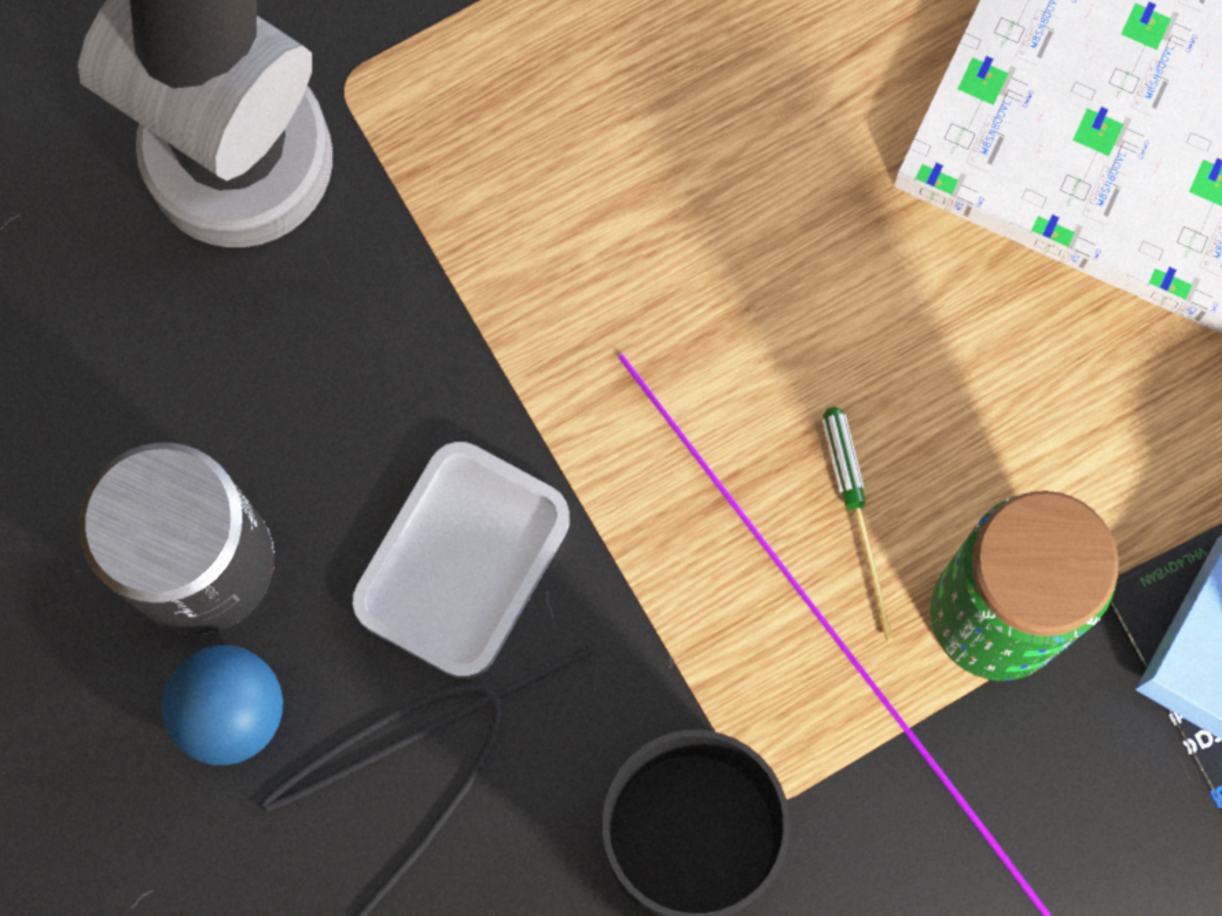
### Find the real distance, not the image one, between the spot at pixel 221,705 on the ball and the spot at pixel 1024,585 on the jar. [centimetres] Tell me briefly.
Around 37.8 cm.

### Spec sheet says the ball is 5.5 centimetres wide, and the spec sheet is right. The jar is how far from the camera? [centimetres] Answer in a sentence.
It's 104.3 cm away.

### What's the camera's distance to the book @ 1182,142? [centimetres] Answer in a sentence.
The depth is 123.4 cm.

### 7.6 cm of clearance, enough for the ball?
yes

